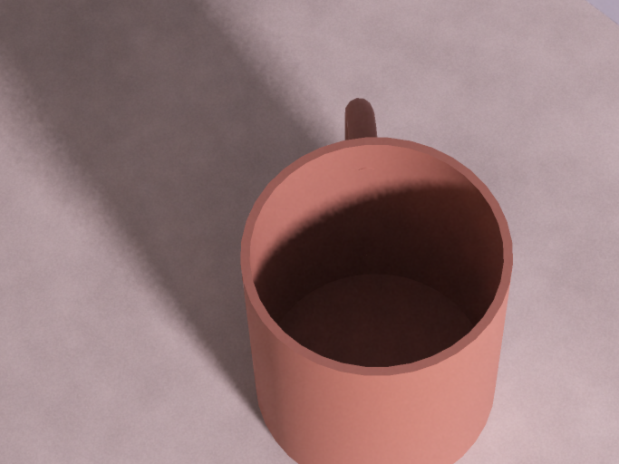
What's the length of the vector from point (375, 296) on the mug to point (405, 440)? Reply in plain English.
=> In the real scene, point (375, 296) on the mug and point (405, 440) are separated by 0.083 metres, point to point.
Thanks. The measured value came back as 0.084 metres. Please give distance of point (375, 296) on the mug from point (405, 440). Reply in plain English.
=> In the real scene, point (375, 296) on the mug and point (405, 440) are separated by 0.084 metres, point to point.
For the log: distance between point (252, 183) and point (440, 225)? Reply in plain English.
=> The direct distance between point (252, 183) and point (440, 225) works out to 0.101 metres.
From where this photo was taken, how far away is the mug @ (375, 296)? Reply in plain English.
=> The z-distance from the camera to the mug @ (375, 296) is 0.692 metres.
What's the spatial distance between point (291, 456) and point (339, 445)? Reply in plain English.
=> Between point (291, 456) and point (339, 445), the distance is 0.04 metres.
